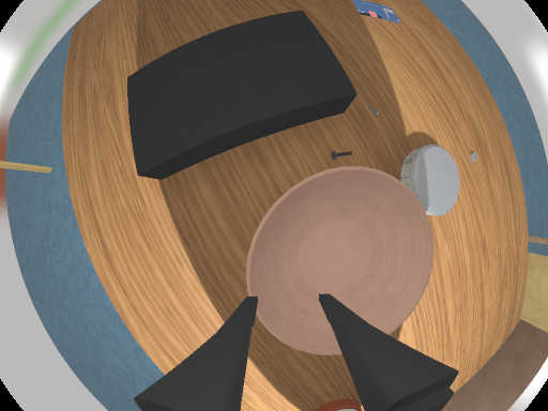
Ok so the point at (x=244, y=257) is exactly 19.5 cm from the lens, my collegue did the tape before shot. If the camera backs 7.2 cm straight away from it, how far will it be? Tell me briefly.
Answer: It works out to 26.7 cm.
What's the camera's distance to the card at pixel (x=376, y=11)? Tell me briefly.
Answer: It's 18.2 cm away.
